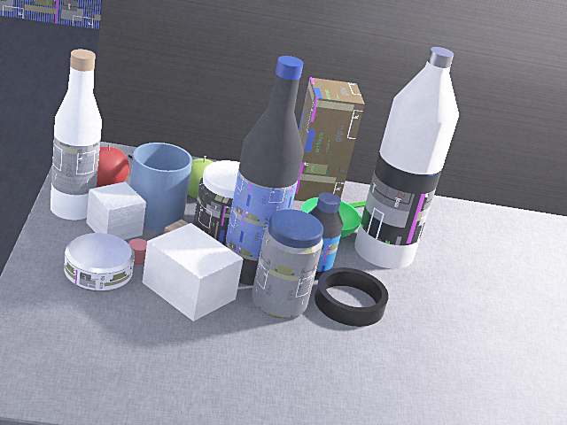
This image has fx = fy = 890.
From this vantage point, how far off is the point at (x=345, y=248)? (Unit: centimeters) 128 centimeters, roughly.
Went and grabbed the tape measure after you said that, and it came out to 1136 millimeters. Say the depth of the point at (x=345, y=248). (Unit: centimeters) 113.6 centimeters.
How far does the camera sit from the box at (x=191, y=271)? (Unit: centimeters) It's 93.6 centimeters away.
